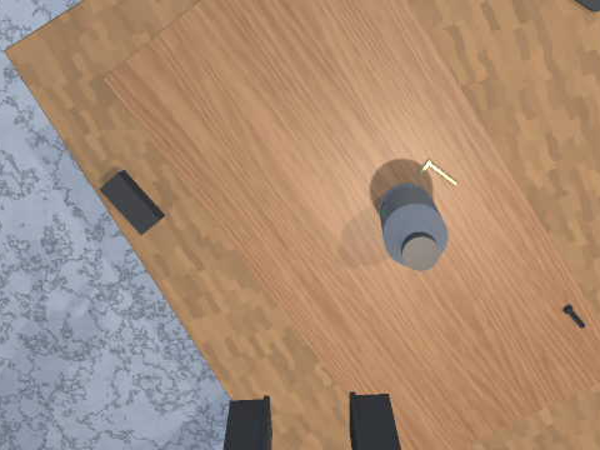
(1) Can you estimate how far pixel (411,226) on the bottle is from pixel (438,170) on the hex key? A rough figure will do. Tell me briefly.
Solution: Just about 0.11 metres.
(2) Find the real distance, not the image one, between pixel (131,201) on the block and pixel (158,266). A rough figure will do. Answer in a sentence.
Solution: That's roughly 0.08 metres.
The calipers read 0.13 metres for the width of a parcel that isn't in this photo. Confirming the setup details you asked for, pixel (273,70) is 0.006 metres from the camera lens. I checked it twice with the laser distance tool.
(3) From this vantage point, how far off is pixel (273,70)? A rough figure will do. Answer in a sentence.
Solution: That 0.006 metres doesn't fit this picture. I'd estimate 0.52 metres.
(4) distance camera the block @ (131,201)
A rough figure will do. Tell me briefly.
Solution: 0.56 metres, roughly.
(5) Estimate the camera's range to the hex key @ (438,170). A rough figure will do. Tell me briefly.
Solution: Maybe 0.53 metres.
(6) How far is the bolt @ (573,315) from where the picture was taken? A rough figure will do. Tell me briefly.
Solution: Around 0.56 metres.
